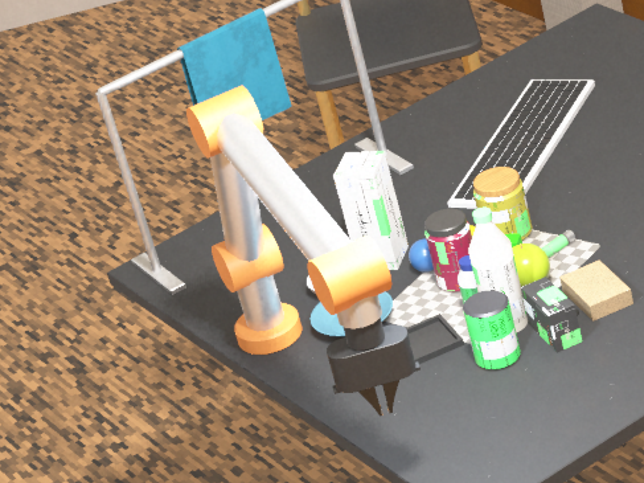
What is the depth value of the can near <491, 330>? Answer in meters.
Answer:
3.64 m.
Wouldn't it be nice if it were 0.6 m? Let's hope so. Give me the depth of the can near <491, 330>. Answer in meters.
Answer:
3.64 m.
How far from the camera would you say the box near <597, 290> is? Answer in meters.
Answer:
3.76 m.
